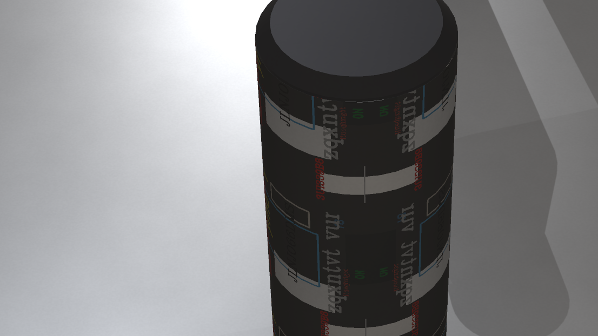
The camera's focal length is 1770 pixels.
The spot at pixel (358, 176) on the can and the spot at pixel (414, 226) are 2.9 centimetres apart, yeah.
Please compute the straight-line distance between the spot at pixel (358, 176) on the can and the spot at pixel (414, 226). 2.9 centimetres
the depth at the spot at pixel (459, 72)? 65.9 centimetres
